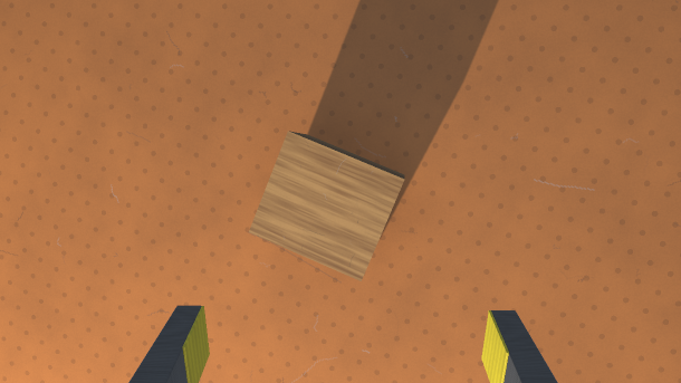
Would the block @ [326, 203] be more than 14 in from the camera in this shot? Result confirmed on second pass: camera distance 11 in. no
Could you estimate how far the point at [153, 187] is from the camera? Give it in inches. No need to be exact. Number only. 14
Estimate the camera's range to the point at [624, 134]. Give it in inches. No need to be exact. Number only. 12
